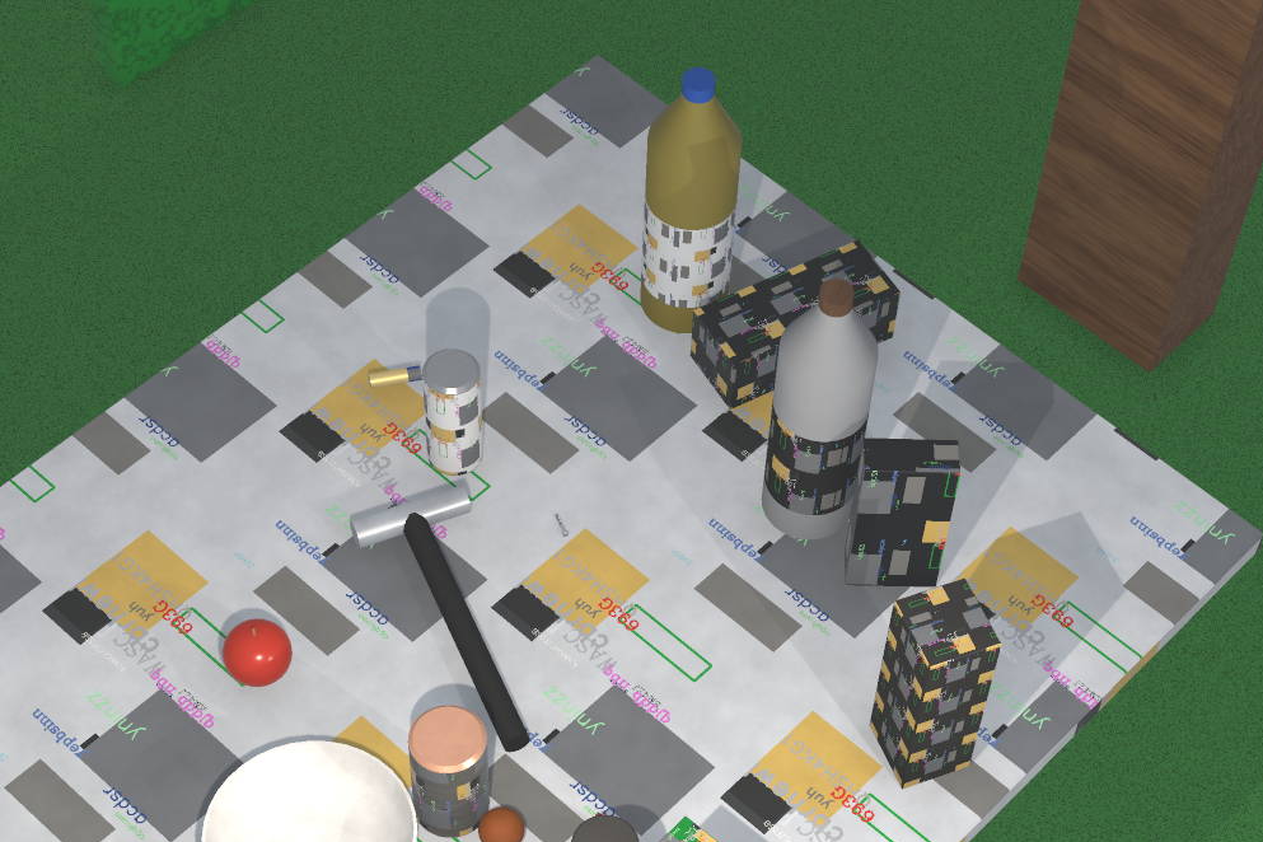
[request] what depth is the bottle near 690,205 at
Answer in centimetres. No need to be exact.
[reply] The z-distance from the camera to the bottle near 690,205 is 248 cm.
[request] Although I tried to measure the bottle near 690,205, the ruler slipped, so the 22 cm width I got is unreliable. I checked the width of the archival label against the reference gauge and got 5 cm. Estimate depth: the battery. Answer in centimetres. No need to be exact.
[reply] The battery has a depth from the camera of 257 cm.
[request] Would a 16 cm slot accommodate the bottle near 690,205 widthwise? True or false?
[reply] true
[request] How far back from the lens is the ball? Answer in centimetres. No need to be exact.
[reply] The range from the camera to the ball is 227 cm.
